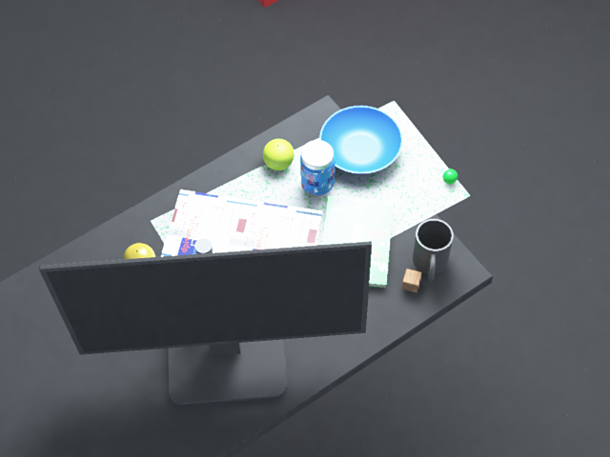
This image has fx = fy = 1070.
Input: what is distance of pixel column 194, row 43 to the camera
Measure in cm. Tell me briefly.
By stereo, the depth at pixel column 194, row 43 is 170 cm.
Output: 170 cm, as you mentioned.
